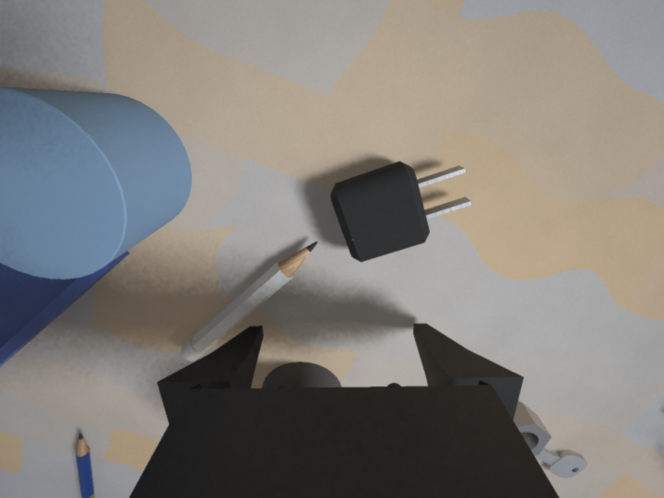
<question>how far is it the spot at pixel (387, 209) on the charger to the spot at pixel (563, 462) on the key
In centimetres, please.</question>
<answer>19.9 cm.</answer>
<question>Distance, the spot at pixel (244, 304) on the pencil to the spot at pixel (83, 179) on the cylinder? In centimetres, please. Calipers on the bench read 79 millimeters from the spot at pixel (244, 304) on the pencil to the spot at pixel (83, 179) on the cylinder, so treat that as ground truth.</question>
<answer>7.9 cm.</answer>
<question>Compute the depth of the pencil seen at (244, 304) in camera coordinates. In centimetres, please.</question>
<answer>14.6 cm.</answer>
